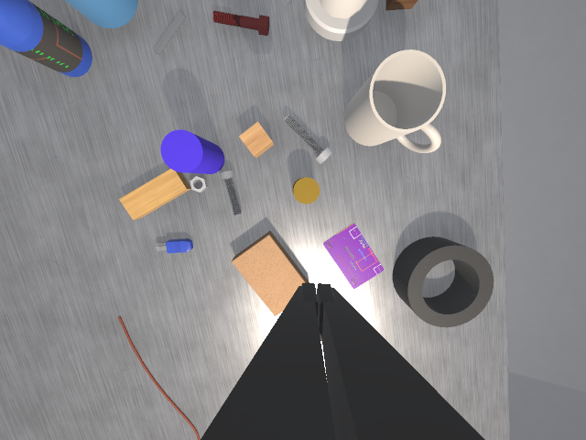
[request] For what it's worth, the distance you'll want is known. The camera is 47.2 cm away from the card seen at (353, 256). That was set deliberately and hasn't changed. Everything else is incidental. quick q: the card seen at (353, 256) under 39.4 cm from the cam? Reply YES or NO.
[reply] NO
